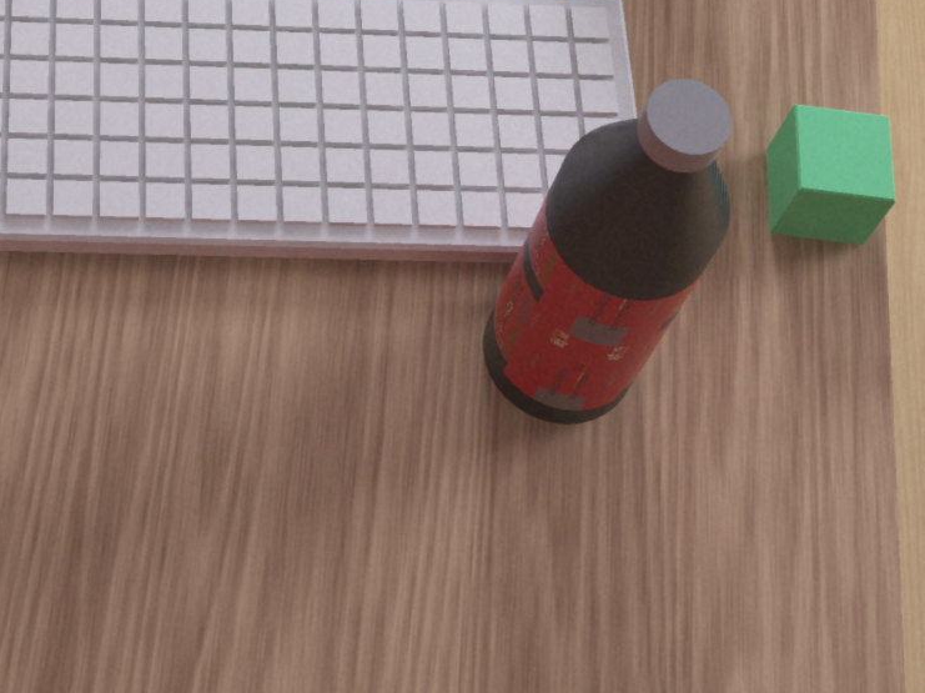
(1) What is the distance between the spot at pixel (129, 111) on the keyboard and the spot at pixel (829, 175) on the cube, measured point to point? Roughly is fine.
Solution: about 12 in
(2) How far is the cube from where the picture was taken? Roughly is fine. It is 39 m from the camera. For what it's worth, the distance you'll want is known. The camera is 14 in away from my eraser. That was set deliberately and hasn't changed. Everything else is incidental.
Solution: That 39 m doesn't fit this picture. I'd estimate 39 in.
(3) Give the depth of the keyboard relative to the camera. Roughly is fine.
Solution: about 39 in
